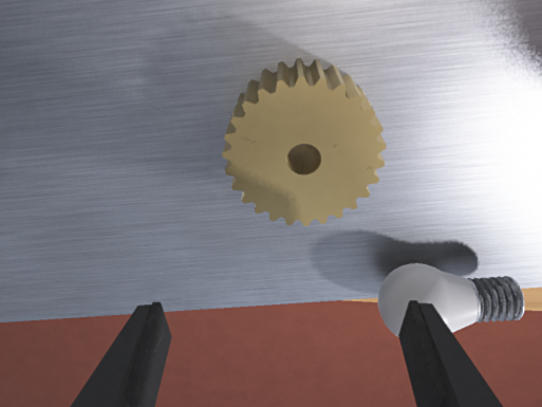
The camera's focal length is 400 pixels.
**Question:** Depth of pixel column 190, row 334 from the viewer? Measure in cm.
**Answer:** 138.4 cm

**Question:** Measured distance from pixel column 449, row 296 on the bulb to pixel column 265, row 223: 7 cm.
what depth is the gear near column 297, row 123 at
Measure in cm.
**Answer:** 10.5 cm

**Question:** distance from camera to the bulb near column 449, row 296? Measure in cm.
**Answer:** 13.6 cm

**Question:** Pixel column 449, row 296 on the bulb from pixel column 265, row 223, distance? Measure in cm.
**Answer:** 7 cm

